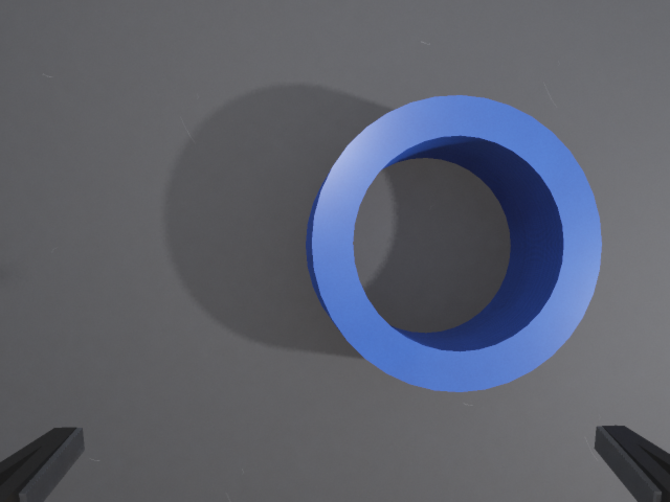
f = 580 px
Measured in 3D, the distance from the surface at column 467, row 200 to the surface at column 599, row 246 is 0.062 meters.
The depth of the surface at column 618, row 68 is 0.26 meters.
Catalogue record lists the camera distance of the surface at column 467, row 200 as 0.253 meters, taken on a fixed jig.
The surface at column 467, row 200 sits 0.253 meters from the camera.
